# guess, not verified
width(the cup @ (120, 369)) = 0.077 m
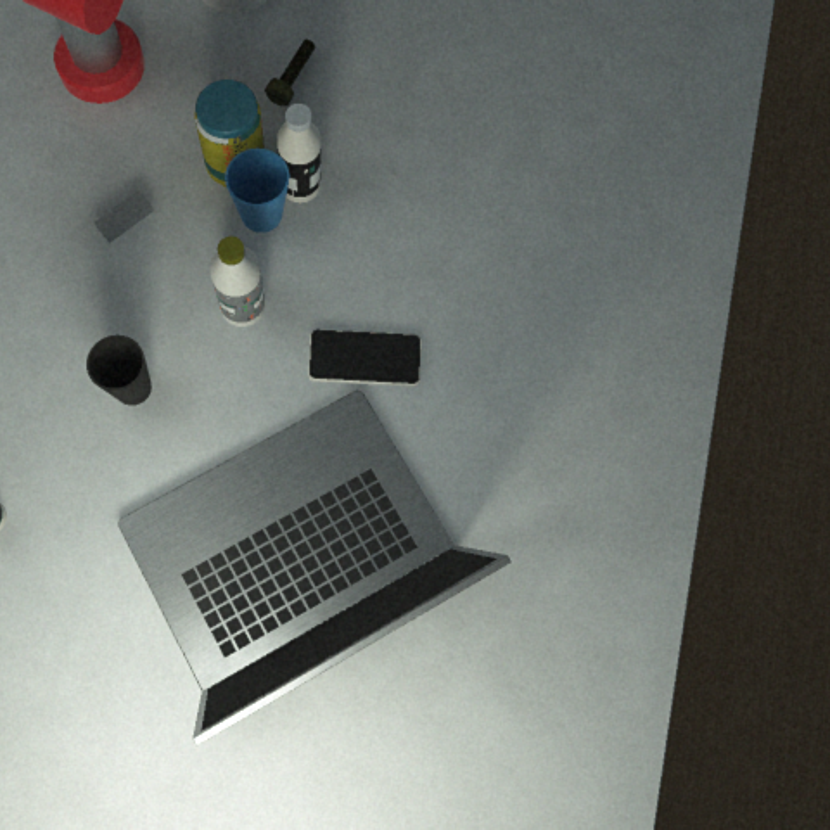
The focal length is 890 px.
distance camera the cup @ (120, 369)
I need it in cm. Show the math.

Actual span ≈ 8.2 cm
Edge pixels: (93, 348), (151, 386)
Apparent span = sqrt((151 - 93)^2 + (386 - 348)^2) = 69 px
Distance from the camera = focal length * actual span / apparent span = 890 * 8.2 / 69 = 105.8 cm
